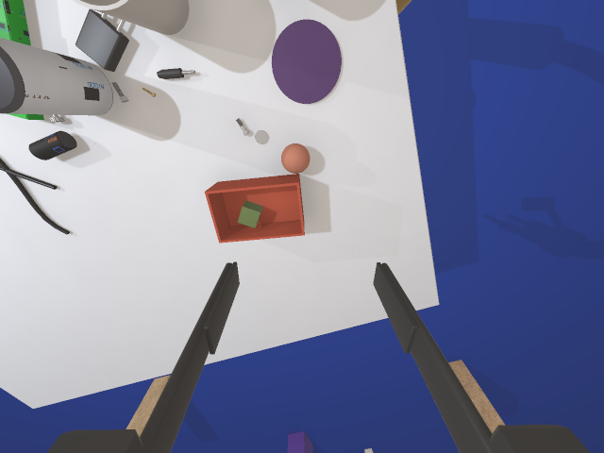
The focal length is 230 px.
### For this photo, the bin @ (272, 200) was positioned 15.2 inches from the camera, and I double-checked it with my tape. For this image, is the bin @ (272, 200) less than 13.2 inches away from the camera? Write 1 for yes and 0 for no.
0

